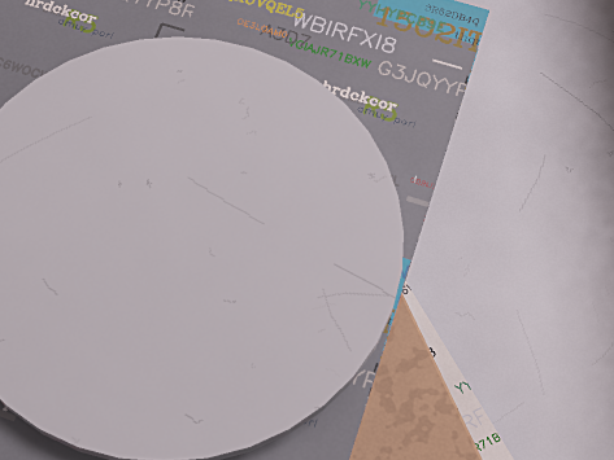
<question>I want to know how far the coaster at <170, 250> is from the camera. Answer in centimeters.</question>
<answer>Depth: 26.6 cm.</answer>
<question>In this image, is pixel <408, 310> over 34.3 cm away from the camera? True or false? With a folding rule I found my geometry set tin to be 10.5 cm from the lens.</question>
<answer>False</answer>
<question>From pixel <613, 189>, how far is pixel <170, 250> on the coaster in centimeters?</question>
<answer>Roughly 21 cm.</answer>
